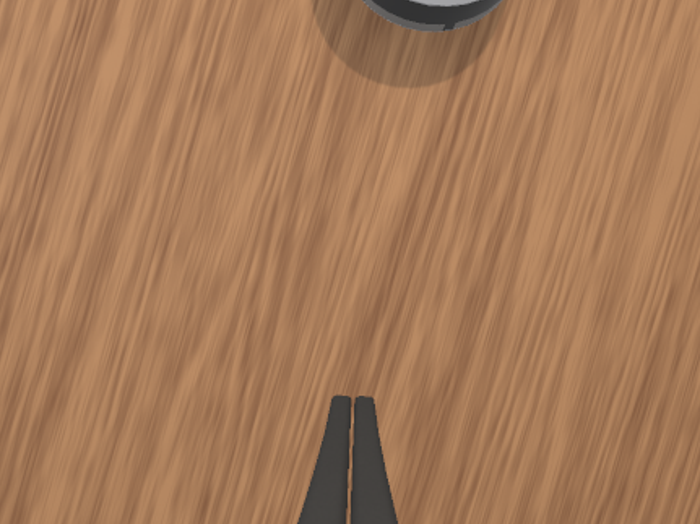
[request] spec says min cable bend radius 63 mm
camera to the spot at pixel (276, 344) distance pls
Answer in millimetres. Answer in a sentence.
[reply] It's 243 mm away.
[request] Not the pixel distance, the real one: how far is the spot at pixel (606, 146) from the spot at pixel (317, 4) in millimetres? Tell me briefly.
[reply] roughly 146 mm
